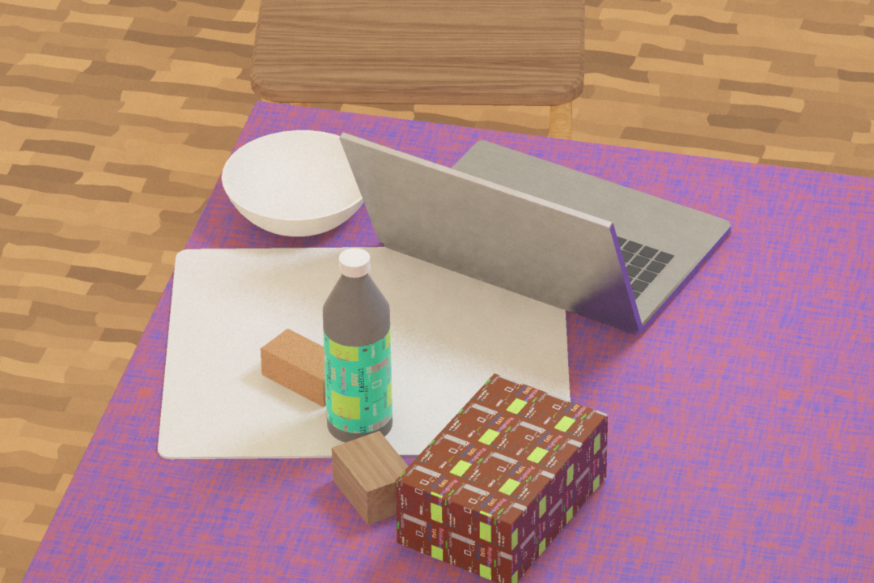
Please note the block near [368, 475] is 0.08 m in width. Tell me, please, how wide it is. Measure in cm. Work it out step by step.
Actual size = 8.0 cm (your figure)
So the width is 8.0 cm.
